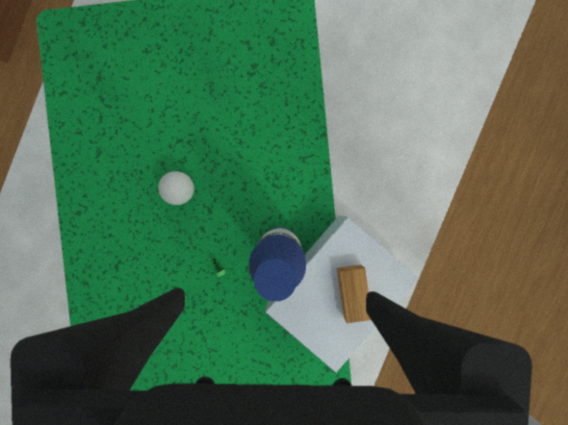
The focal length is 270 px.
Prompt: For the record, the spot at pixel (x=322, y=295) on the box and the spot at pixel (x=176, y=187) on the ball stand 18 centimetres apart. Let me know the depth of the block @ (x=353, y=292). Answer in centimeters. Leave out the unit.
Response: 25

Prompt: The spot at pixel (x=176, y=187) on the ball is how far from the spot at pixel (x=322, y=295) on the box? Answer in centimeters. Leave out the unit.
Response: 18

